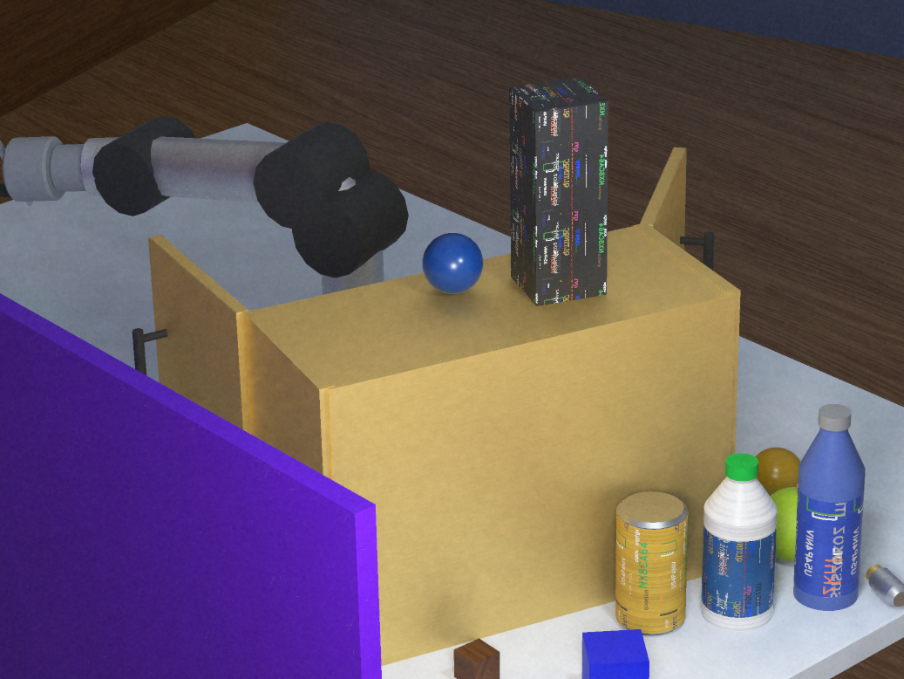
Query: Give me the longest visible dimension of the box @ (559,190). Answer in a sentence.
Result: The overall length of the box @ (559,190) works out to 0.2m.
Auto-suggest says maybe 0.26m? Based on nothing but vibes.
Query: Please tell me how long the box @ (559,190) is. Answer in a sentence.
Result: The overall length of the box @ (559,190) works out to 0.2m.
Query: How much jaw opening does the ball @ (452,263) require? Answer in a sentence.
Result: For the ball @ (452,263), the width is 0.06m.
